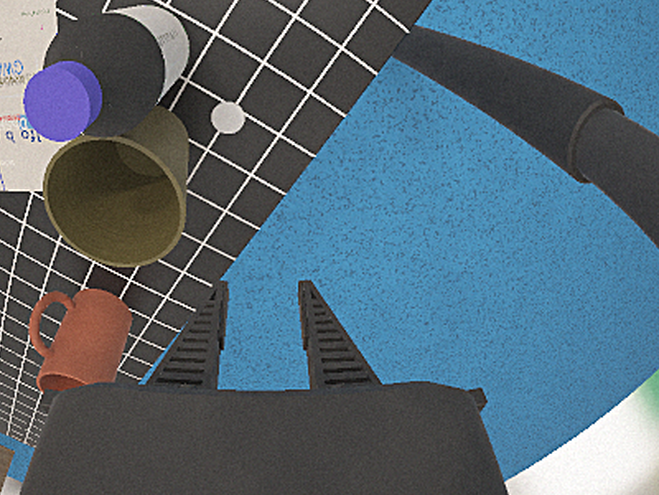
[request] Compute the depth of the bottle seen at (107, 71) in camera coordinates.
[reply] Around 13 cm.
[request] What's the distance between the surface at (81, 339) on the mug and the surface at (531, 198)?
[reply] Around 139 cm.
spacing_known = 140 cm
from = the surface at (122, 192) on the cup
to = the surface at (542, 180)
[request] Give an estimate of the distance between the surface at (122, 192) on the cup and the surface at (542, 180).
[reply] 140 cm.
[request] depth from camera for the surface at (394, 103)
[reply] Around 104 cm.
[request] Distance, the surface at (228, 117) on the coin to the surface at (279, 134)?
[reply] Around 4 cm.
